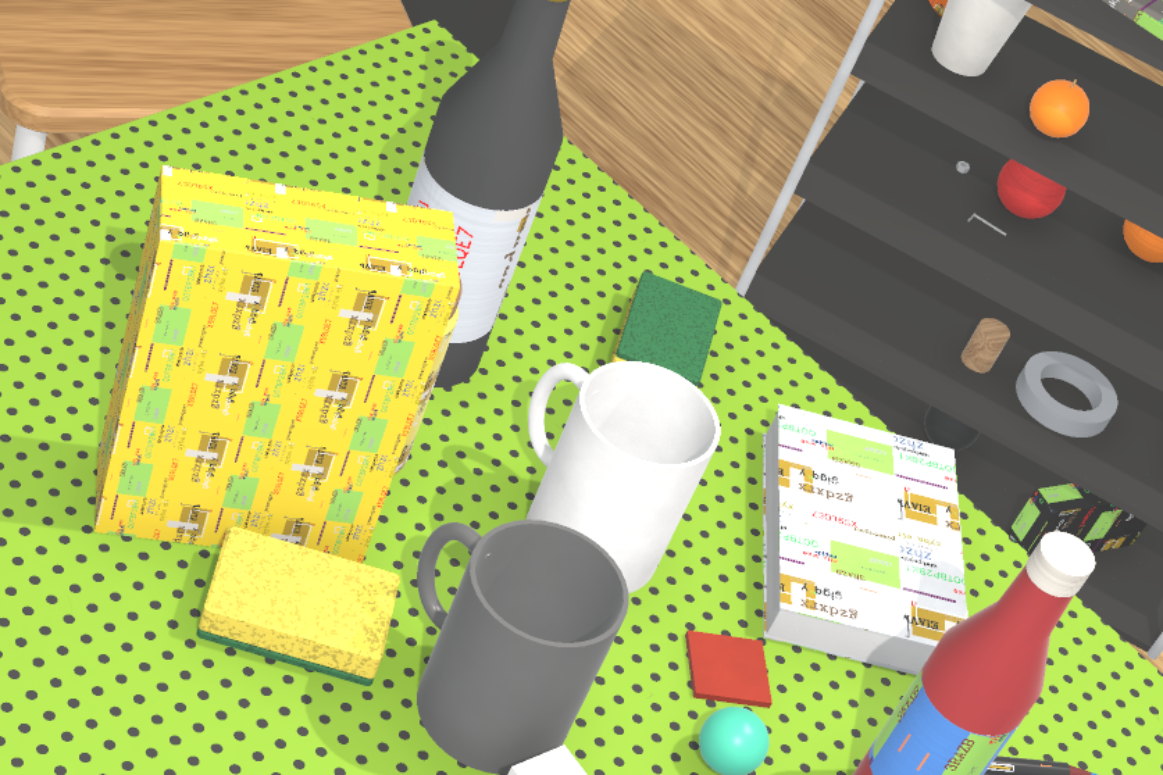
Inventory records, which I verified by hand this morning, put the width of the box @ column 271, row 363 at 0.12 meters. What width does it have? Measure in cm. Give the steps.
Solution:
Physical size = 12.0 cm (your figure)
There's nothing to calculate: the width is 12.0 cm.
